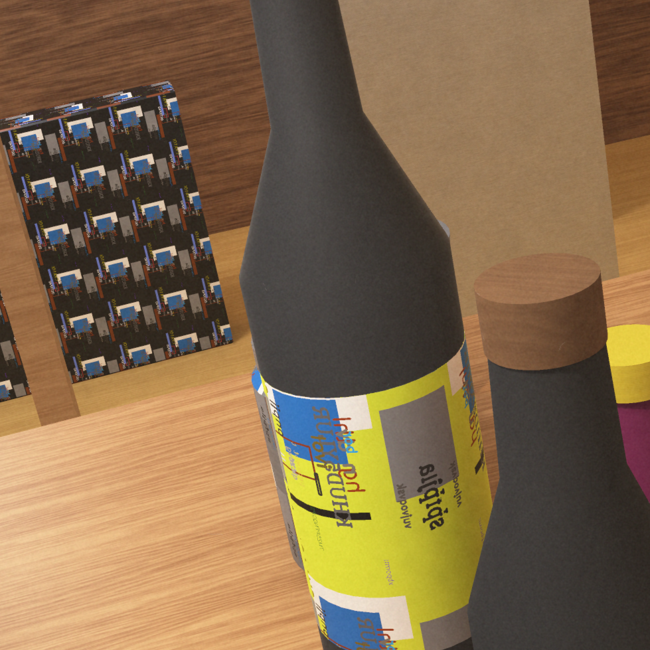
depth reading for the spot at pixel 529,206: 2.212 m
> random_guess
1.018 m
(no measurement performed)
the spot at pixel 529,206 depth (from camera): 2.212 m
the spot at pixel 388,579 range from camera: 0.505 m
